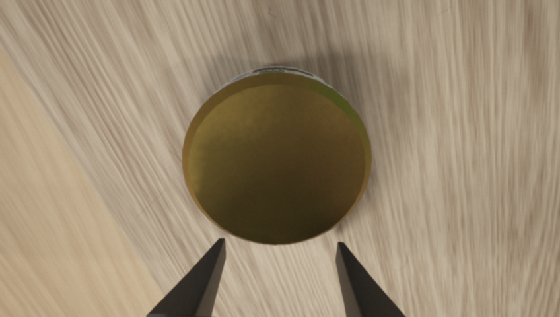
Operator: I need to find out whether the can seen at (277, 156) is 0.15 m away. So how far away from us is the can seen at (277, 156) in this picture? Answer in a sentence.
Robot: In camera coordinates, the can seen at (277, 156) has a depth of 0.12 m.
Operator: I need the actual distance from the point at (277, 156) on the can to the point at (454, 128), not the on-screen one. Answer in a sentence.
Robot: The Euclidean distance from the point at (277, 156) on the can to the point at (454, 128) measures 0.102 m.
